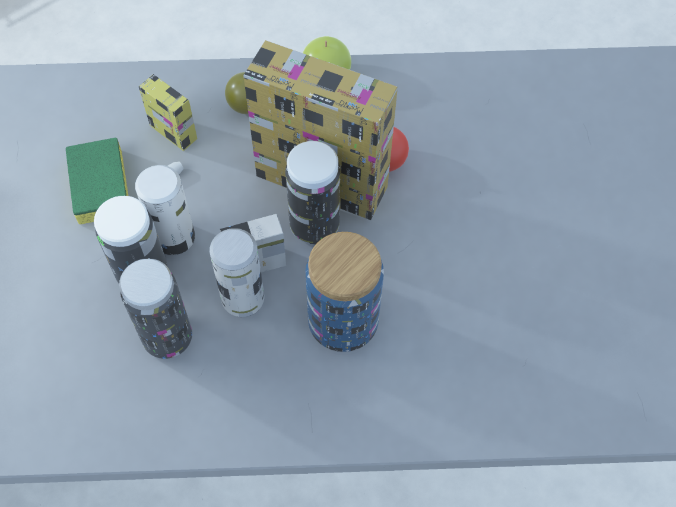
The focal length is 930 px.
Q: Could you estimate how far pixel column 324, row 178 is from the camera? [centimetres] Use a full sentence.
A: Relative to the camera, pixel column 324, row 178 sits at a depth of 105.5 centimetres.
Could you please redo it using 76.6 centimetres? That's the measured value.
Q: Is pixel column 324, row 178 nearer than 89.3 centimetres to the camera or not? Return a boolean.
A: True
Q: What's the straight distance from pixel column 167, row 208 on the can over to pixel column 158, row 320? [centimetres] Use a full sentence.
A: From pixel column 167, row 208 on the can to pixel column 158, row 320 it is 10.2 centimetres.
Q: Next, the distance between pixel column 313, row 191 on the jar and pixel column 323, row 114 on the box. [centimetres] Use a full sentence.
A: The distance from pixel column 313, row 191 on the jar to pixel column 323, row 114 on the box is 6.5 centimetres.
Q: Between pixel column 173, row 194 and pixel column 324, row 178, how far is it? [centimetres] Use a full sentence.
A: As the crow flies, pixel column 324, row 178 to pixel column 173, row 194 is 12.6 centimetres.
